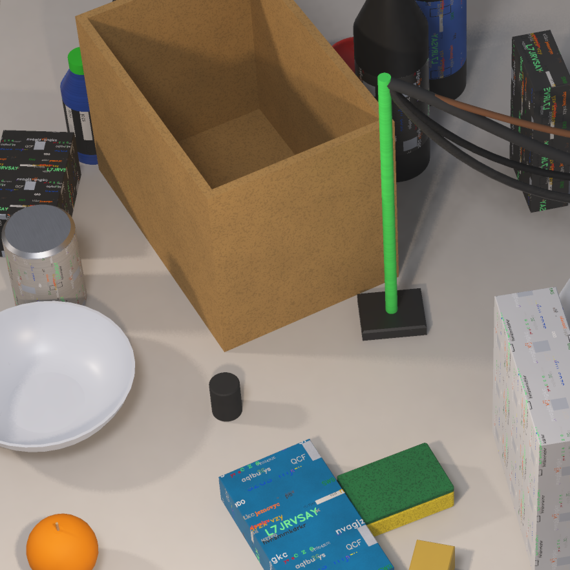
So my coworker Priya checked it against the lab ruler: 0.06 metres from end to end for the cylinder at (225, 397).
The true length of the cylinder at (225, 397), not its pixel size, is 0.06 metres.
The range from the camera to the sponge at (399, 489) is 2.76 metres.
